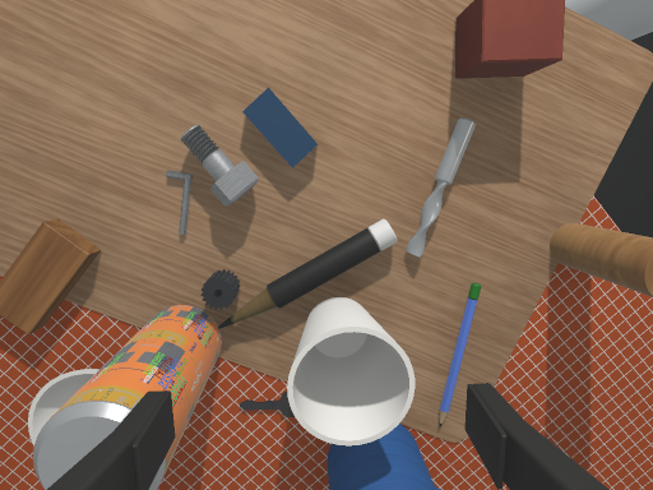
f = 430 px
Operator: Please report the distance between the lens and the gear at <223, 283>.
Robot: 275 millimetres
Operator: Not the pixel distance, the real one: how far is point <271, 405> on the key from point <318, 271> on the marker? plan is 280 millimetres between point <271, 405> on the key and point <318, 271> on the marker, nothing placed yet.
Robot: 112 millimetres
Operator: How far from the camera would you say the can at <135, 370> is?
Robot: 200 millimetres
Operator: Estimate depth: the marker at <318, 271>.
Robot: 282 millimetres
